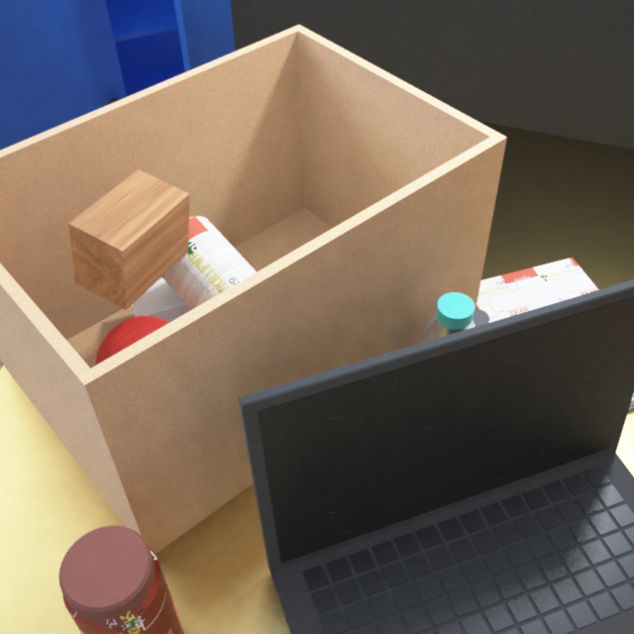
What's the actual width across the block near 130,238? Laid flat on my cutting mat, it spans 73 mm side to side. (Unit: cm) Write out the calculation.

Real size: about 7.3 cm (as stated)
Answer: 7.3 cm
